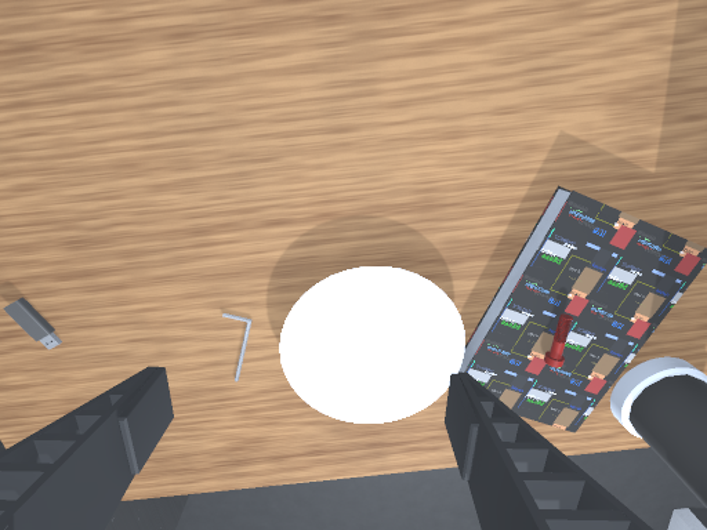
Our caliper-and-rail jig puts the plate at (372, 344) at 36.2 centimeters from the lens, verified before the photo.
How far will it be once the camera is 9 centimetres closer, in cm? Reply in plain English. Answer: Going by the figure you gave, it's 27.2 centimetres.
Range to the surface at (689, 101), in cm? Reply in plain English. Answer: Depth: 29.5 centimetres.
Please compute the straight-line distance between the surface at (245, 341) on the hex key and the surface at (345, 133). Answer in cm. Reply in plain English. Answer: I get 21 centimetres.
